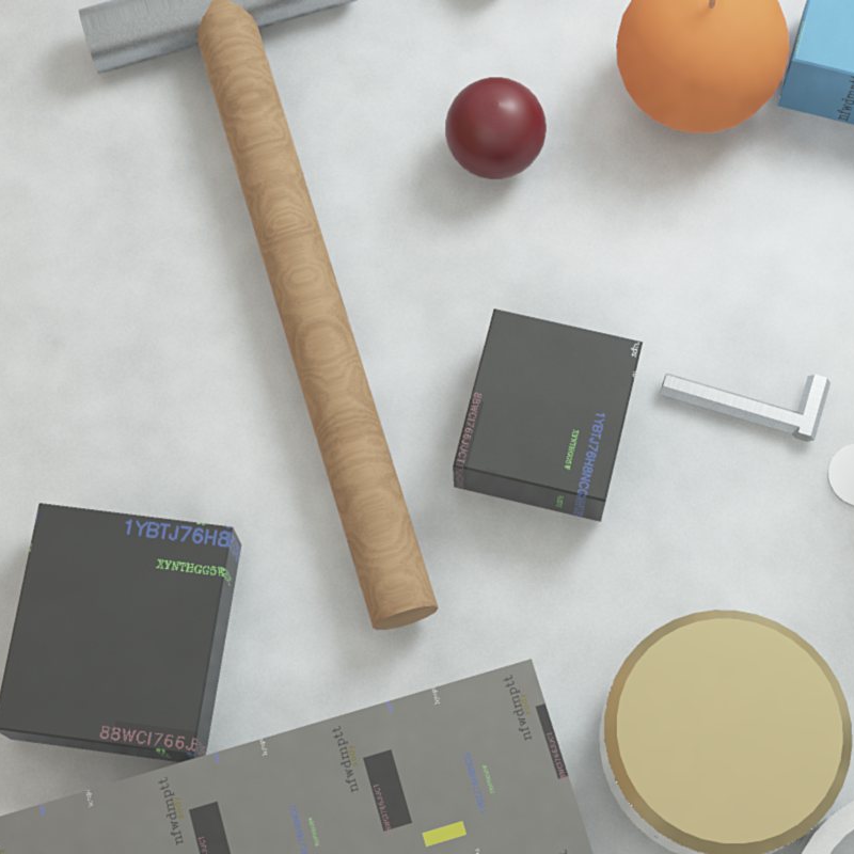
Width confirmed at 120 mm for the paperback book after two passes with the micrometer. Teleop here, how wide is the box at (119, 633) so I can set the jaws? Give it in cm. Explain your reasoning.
Depth ≈ 65.5 cm
Endpoints: (16, 615), (223, 650)
Span in the image = √((223 − 16)² + (650 − 615)²) = 210 px
Focal length ≈ 1830 px
Actual span = depth × span in the image / focal length = 65.5 × 210 / 1830 = 7.5 cm
